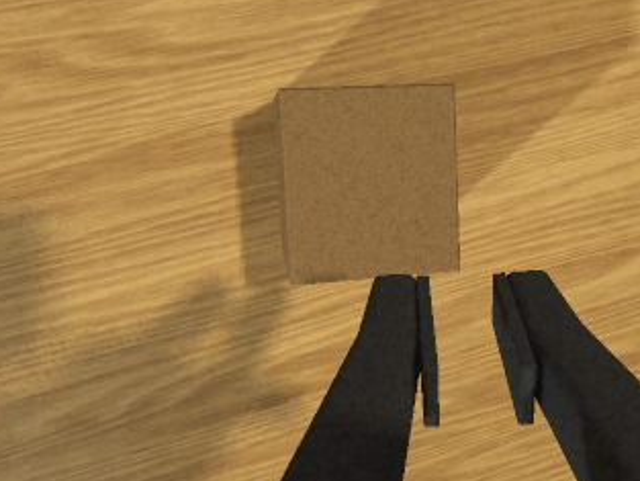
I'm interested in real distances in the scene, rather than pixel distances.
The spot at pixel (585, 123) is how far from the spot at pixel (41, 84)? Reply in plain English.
Looks like 230mm.
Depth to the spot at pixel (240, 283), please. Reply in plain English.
274mm or so.
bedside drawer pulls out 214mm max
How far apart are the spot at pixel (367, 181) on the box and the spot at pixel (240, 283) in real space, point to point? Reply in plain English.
Approximately 92mm.
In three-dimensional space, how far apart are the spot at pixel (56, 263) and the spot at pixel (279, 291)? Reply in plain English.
Approximately 89mm.
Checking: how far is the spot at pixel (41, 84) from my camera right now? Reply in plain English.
254mm, roughly.
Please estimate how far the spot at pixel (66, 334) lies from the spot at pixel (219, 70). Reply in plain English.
123mm or so.
